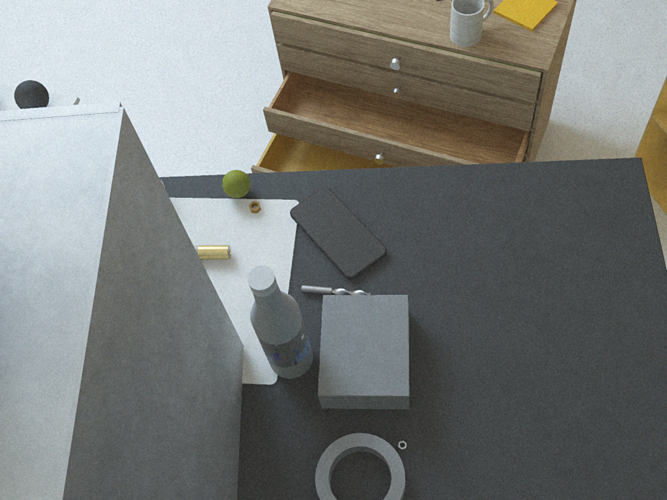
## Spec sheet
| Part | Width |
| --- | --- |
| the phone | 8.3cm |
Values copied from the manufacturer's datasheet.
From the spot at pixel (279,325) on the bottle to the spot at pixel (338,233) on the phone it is 29.5cm.
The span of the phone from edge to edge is 8.3cm.
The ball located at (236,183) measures 4.7cm across.
